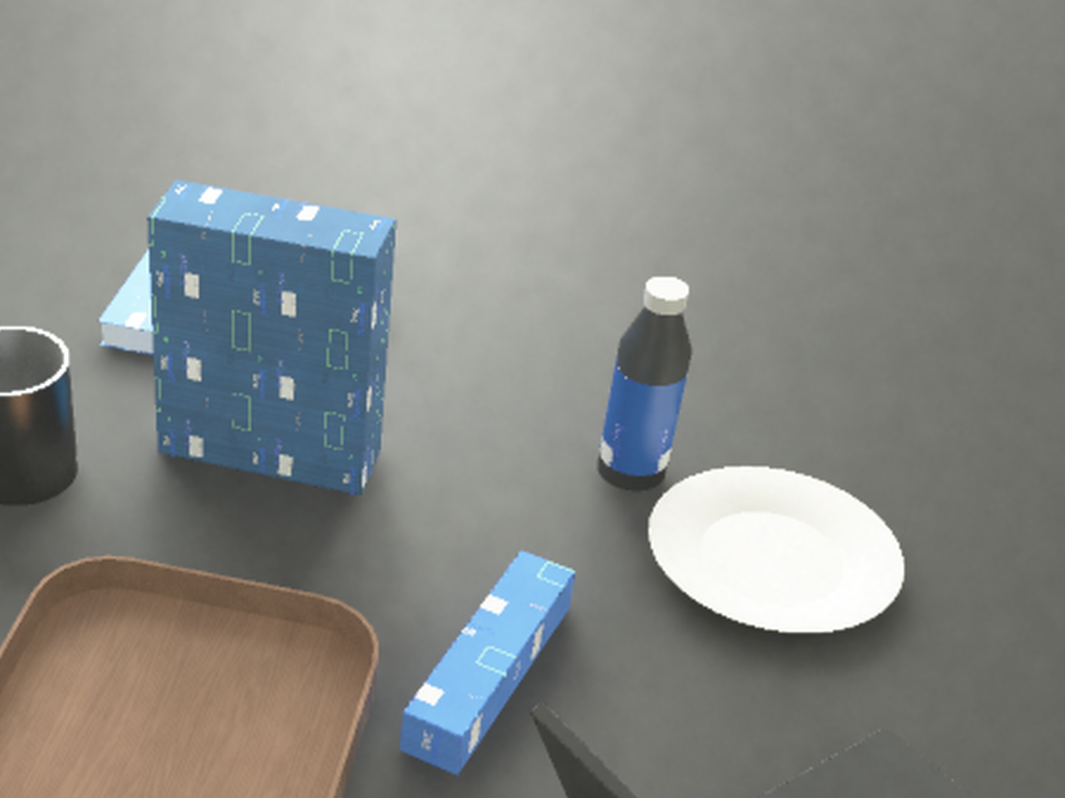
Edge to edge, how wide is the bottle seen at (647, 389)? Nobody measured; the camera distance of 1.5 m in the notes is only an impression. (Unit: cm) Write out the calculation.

Depth ≈ 119.7 cm
Endpoints: (612, 376), (682, 390)
Size in pixels = √((682 − 612)² + (390 − 376)²) = 71 px
Focal length ≈ 1650 px
Actual size = depth × size in pixels ÷ focal length = 119.7 × 71 ÷ 1650 = 5.2 cm
